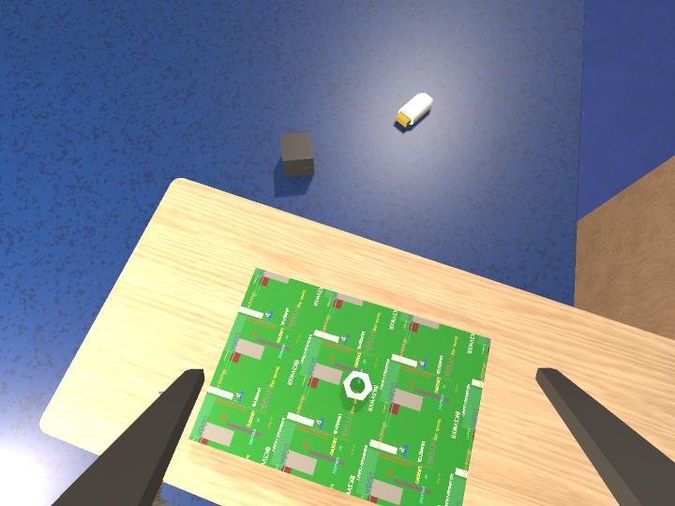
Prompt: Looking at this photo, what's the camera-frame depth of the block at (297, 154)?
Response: Along the camera's viewing axis, the block at (297, 154) is 362 millimetres out.

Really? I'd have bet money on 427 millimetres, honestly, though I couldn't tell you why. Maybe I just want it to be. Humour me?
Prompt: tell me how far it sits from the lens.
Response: The depth of the block at (297, 154) is 362 millimetres.

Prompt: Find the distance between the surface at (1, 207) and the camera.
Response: The range from the camera to the surface at (1, 207) is 371 millimetres.

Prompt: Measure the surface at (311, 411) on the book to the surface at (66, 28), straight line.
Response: The segment joining the surface at (311, 411) on the book and the surface at (66, 28) has a length of 489 millimetres.

